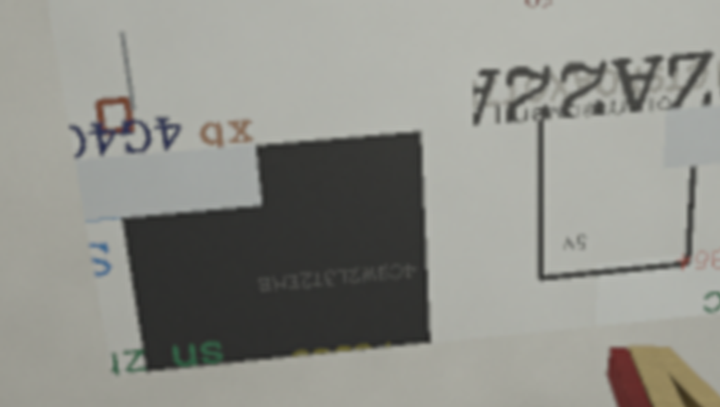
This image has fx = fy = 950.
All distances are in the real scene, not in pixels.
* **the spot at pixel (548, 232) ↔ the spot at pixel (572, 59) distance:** 39 millimeters
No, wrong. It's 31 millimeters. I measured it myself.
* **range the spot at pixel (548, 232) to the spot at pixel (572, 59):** 31 millimeters
